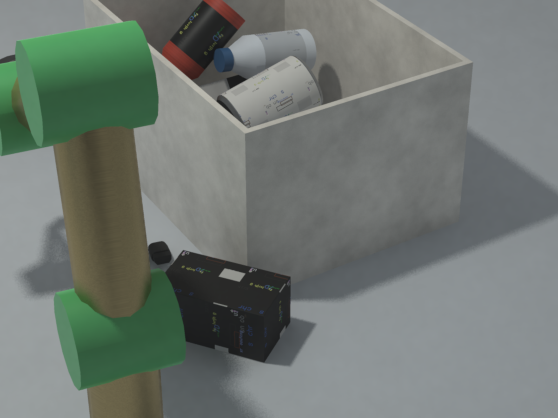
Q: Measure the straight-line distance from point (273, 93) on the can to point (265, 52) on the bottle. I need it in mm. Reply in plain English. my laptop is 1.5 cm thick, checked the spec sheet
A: 133 mm
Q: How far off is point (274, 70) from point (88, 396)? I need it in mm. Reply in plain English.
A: About 538 mm apart.
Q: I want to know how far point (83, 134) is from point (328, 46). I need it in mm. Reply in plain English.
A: That's roughly 770 mm.
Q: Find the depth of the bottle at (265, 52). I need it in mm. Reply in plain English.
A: Looks like 1684 mm.
